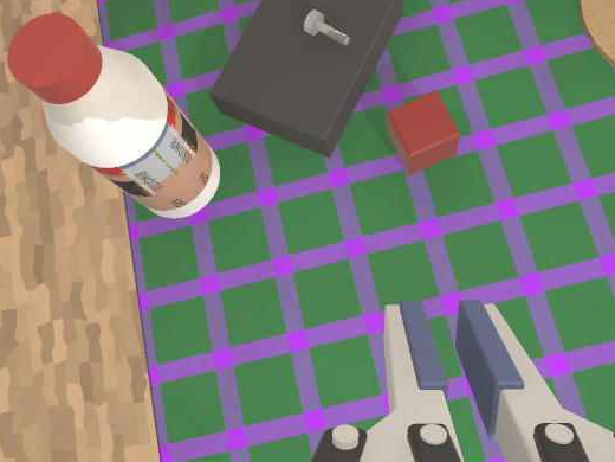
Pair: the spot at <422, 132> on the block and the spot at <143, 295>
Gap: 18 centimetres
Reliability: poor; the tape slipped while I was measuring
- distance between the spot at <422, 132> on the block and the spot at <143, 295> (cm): 17
